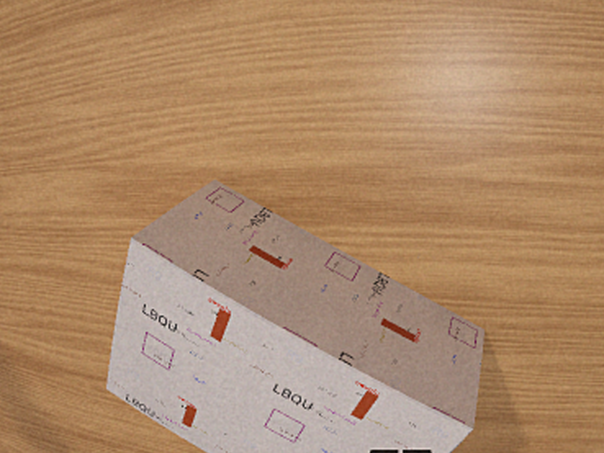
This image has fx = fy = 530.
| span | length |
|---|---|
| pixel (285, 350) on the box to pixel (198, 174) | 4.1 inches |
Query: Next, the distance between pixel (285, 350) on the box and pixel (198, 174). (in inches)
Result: 4.1 inches.
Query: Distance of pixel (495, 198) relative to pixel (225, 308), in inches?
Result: 4.5 inches.
